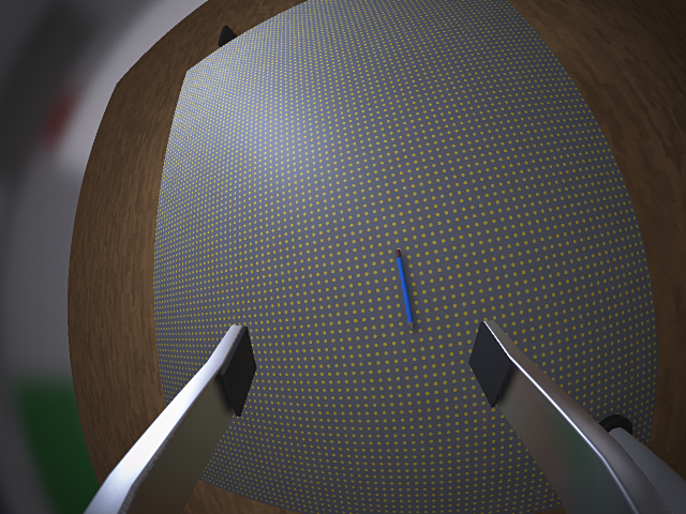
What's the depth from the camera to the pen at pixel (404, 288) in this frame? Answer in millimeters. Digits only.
408
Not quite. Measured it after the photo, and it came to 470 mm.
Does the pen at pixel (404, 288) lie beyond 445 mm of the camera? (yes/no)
yes
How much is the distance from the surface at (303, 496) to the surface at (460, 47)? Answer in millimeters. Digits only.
1105
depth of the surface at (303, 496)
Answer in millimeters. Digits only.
473
